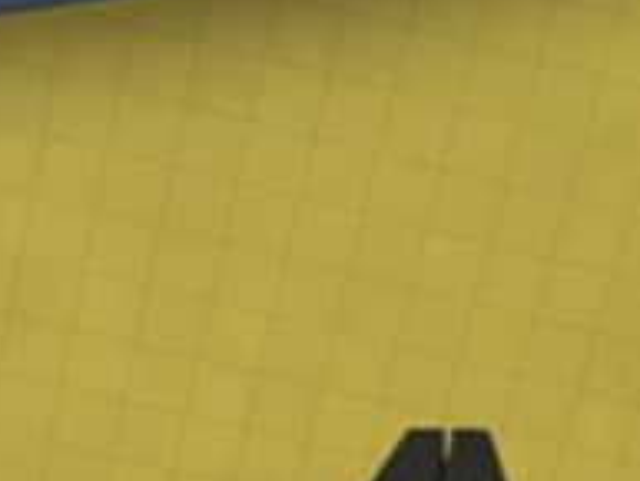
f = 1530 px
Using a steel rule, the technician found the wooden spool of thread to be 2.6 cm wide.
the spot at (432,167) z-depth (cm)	28
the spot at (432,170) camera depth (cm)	28
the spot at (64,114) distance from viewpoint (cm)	29
